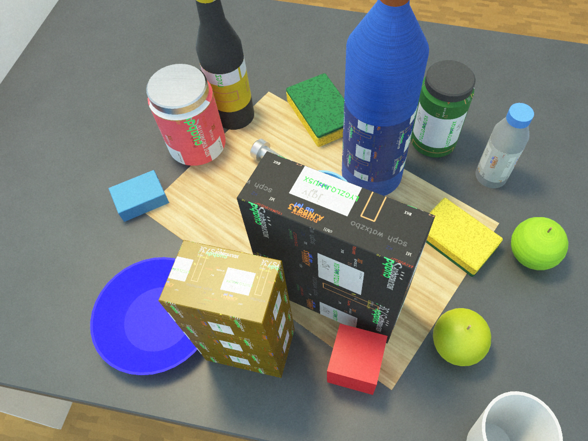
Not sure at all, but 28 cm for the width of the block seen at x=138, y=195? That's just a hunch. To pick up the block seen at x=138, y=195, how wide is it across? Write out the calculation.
Depth ≈ 70.2 cm
Opposite edges: (115, 205), (161, 186)
Apparent span = √((161 − 115)² + (205 − 186)²) = 50 px
Focal length ≈ 520 px
Physical span = depth × apparent span ÷ focal length = 70.2 × 50 ÷ 520 = 6.8 cm
